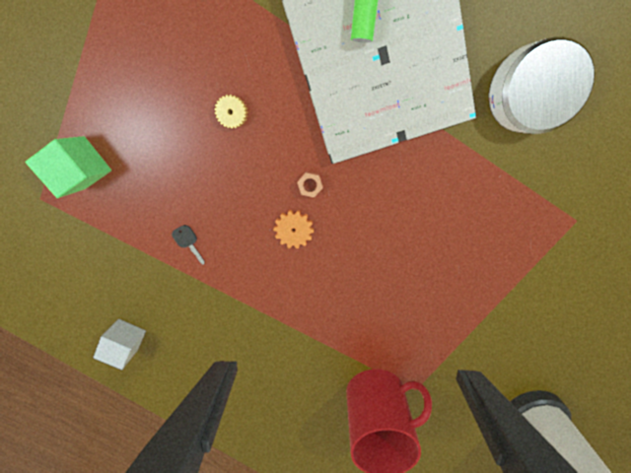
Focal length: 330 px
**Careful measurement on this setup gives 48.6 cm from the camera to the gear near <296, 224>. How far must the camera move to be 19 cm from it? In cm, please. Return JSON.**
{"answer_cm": 29.6}

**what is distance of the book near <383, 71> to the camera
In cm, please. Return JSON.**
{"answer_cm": 39.9}

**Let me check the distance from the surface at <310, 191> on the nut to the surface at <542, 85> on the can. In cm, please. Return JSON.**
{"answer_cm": 30.7}

